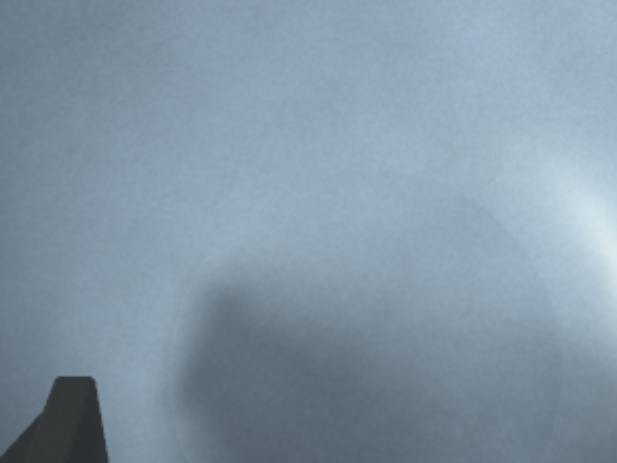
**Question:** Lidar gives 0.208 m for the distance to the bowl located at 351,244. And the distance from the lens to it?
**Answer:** The stated value is 0.208 m.

